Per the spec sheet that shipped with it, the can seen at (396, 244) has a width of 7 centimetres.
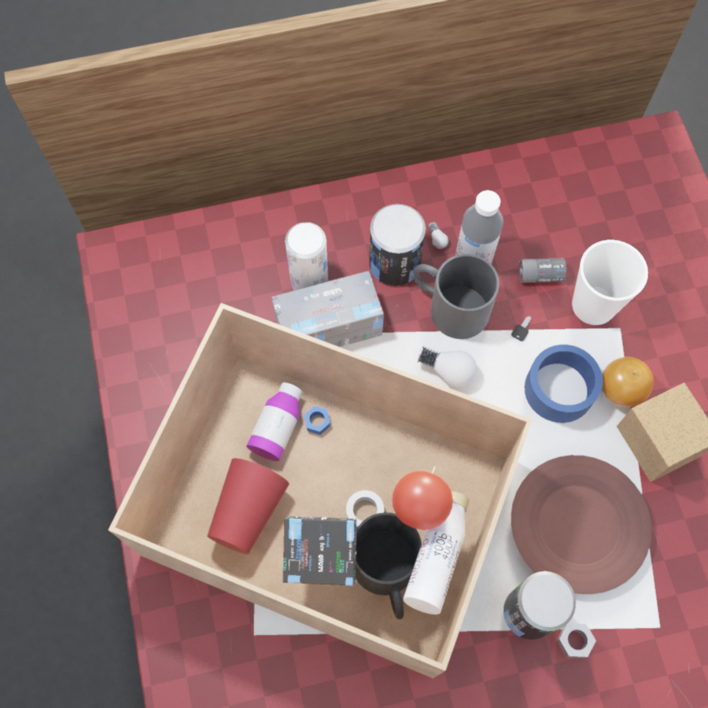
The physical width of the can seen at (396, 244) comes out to 7 centimetres.
